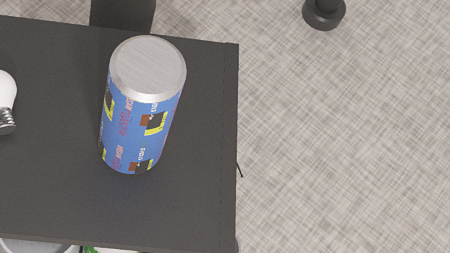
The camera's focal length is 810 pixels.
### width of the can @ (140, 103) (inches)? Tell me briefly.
About 2 inches across.

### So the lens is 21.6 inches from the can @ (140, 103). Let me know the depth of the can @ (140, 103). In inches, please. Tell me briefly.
No need to estimate: it's 21.6 inches.

